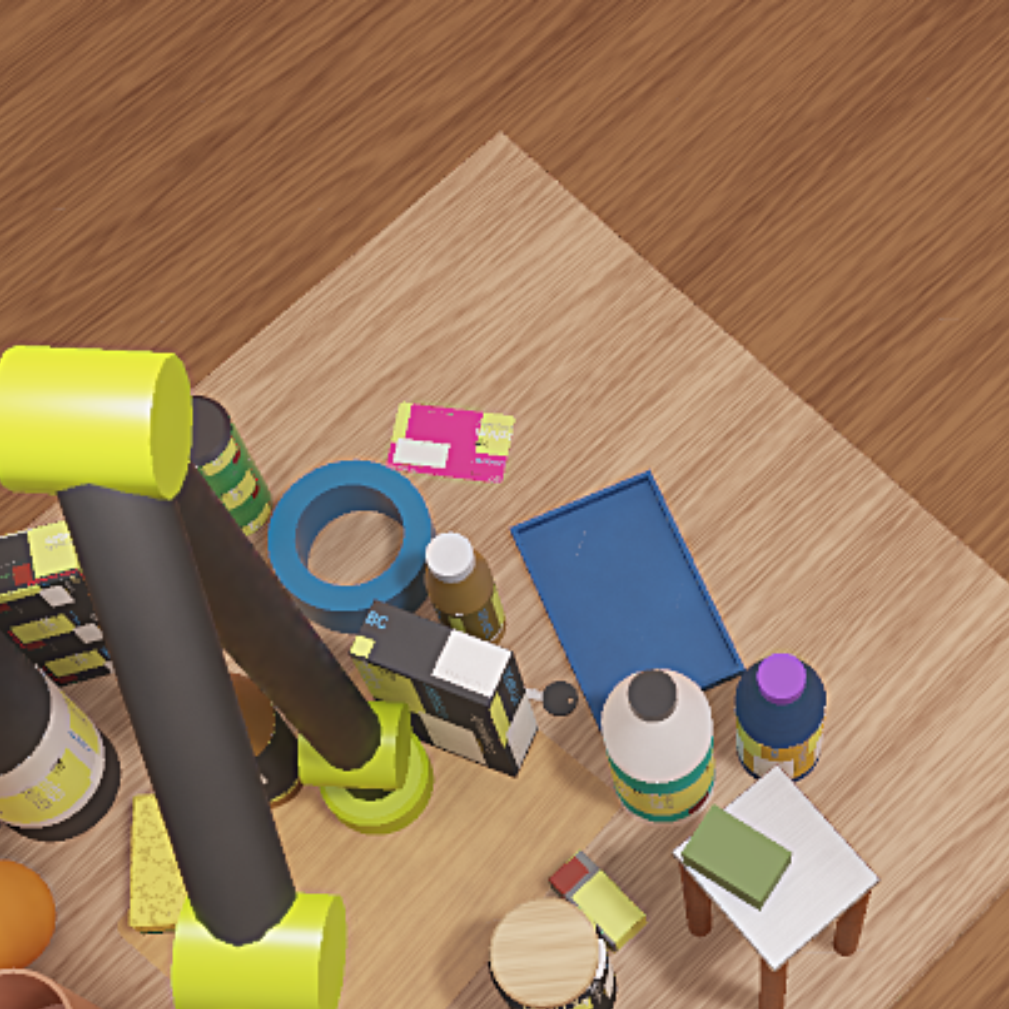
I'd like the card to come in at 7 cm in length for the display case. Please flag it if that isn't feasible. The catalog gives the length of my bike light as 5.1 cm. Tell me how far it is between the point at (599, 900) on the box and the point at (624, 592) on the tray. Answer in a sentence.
From the point at (599, 900) on the box to the point at (624, 592) on the tray it is 23 cm.

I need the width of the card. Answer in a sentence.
The width of the card is 5 cm.

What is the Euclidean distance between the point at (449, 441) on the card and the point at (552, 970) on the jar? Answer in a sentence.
The direct distance between the point at (449, 441) on the card and the point at (552, 970) on the jar works out to 45 cm.

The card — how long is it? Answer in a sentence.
The overall length of the card works out to 8 cm.

